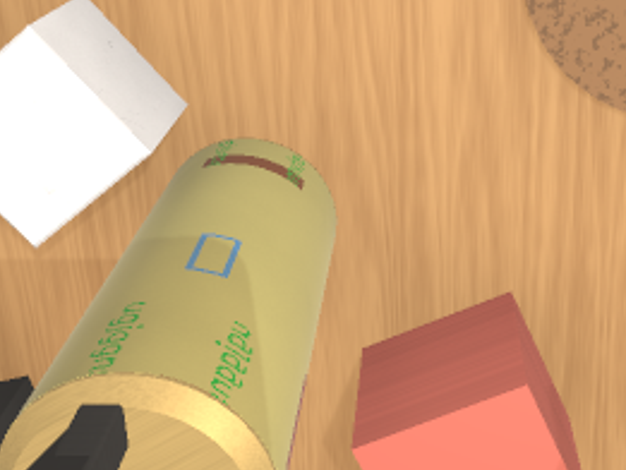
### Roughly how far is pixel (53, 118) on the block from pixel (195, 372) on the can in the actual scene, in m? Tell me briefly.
That's roughly 0.1 metres.

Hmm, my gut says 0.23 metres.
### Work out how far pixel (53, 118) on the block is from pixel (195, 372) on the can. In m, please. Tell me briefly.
Somewhere around 0.1 metres.

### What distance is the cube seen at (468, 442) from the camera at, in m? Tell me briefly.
About 0.27 metres.

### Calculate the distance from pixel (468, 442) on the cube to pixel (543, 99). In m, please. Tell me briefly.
I'd say 0.1 metres.

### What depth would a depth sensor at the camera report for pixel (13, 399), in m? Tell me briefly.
That's 0.33 metres.

